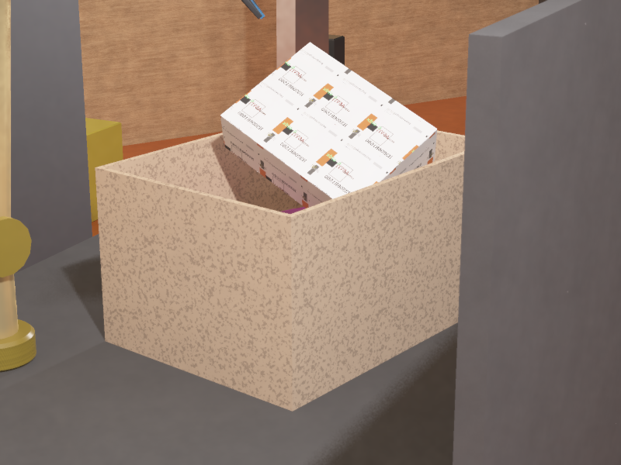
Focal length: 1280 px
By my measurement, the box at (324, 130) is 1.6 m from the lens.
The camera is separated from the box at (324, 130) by 1.6 m.
